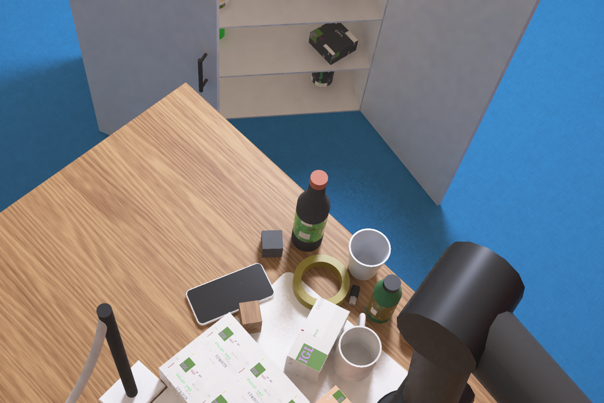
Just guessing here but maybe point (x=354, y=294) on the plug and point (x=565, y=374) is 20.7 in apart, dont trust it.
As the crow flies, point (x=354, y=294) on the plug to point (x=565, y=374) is 24.7 in.
